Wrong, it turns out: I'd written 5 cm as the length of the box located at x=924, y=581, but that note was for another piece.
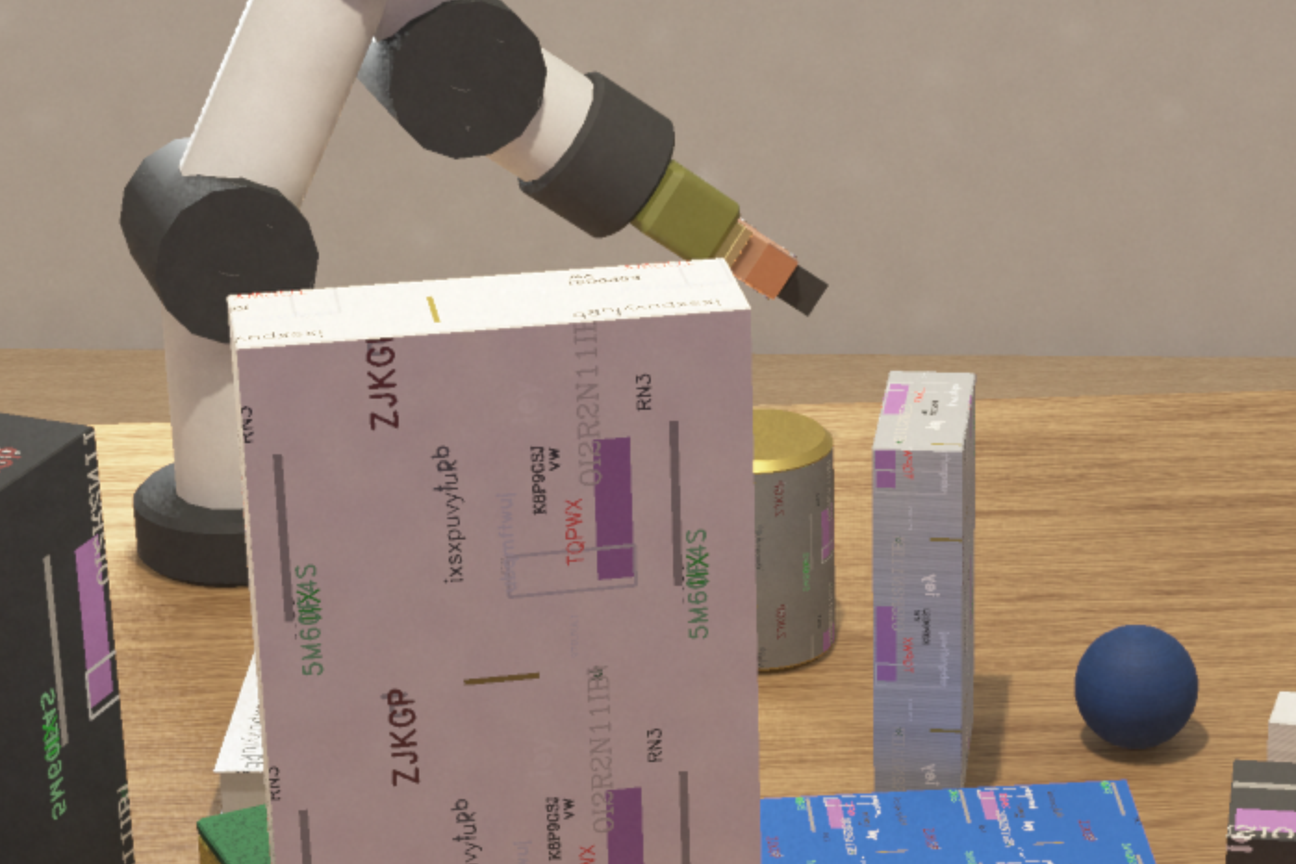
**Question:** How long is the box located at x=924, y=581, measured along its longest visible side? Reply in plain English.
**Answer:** The span of the box located at x=924, y=581 along its longest direction is 18 cm.

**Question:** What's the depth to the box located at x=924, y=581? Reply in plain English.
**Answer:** The depth at the box located at x=924, y=581 is 166 cm.

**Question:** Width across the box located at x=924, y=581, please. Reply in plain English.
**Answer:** Edge to edge, the box located at x=924, y=581 spans 4 cm.

